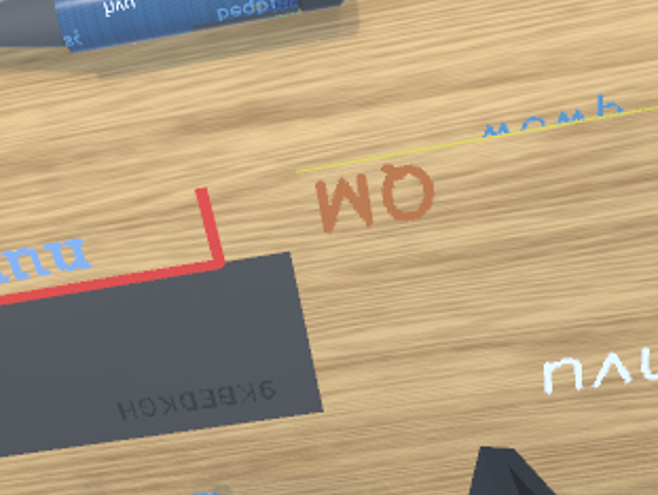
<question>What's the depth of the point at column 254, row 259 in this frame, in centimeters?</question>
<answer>25.8 cm</answer>
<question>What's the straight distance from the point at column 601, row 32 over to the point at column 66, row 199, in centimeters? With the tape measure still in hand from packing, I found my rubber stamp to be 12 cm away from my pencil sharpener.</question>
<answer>13.9 cm</answer>
